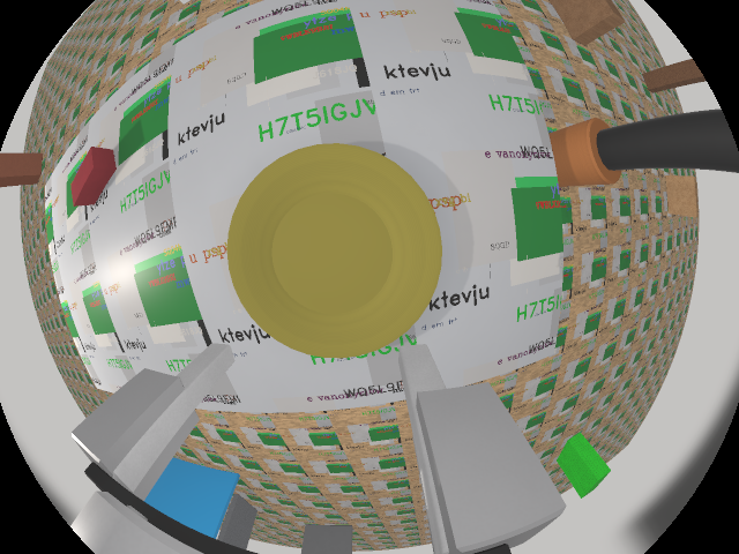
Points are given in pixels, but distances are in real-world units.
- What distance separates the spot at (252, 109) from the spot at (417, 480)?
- 200 centimetres
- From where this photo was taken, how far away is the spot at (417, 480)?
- 128 centimetres
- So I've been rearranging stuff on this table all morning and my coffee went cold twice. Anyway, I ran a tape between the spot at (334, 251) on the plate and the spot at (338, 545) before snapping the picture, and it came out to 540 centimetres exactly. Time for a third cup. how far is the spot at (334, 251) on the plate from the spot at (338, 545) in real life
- 540 centimetres
